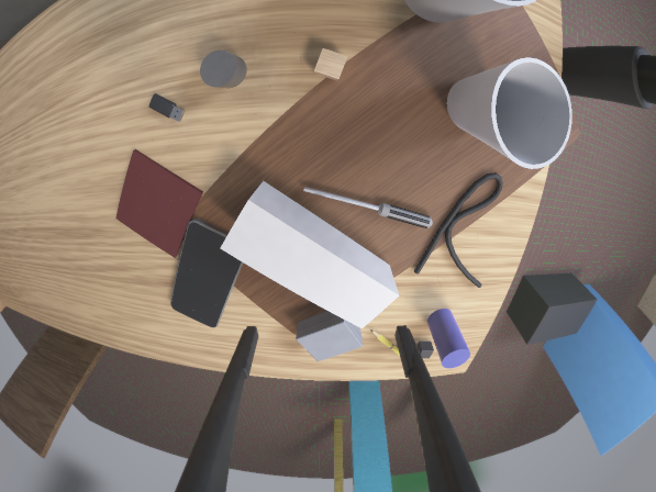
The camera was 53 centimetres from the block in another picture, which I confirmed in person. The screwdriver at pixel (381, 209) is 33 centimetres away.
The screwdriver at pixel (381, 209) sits 33 centimetres from the camera.
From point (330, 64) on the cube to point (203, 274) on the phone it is 33.2 centimetres.
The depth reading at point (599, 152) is 112.7 centimetres.
